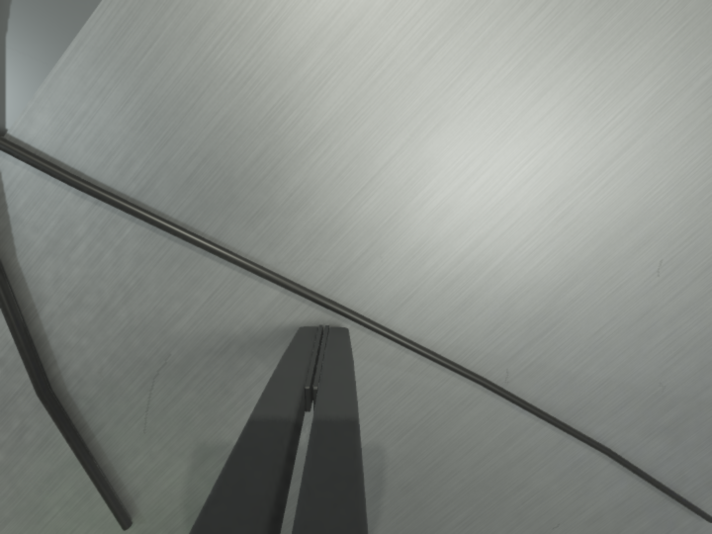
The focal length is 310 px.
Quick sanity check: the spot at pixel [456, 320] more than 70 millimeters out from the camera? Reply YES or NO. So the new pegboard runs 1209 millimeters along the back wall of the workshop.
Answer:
YES.
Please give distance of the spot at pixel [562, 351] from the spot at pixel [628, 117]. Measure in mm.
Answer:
~81 millimeters.
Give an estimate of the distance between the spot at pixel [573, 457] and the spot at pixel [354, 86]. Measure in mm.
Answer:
~167 millimeters.
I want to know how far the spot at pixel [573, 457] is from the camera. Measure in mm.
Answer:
~132 millimeters.
